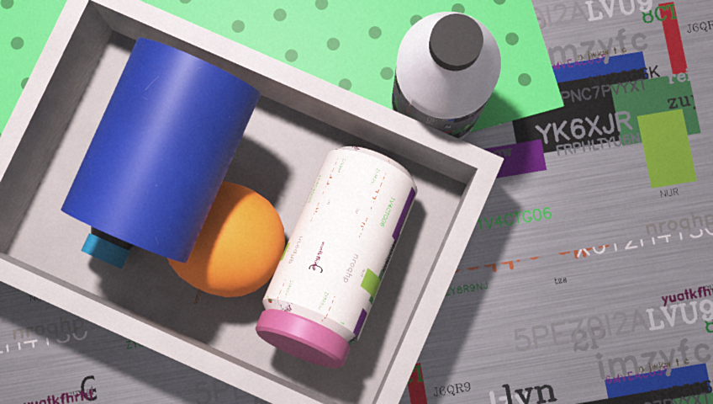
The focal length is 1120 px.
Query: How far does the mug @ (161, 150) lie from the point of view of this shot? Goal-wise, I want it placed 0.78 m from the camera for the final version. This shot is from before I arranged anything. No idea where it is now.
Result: 0.636 m
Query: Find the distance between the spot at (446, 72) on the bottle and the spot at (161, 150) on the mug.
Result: 0.169 m
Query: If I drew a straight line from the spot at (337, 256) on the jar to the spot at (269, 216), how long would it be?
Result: 0.055 m
